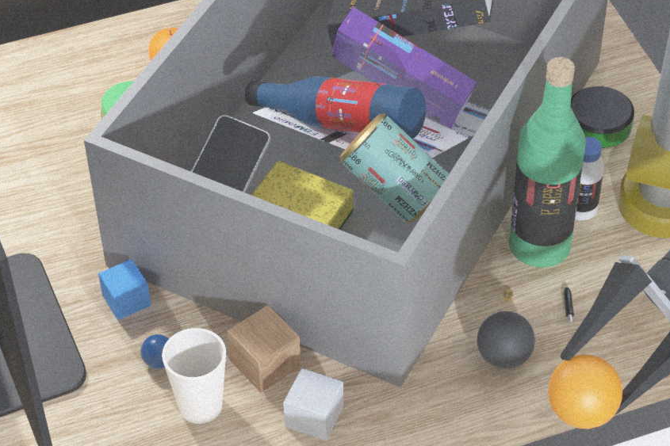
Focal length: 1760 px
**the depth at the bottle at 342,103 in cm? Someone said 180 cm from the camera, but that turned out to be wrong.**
205 cm

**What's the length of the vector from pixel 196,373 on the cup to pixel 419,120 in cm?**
39 cm

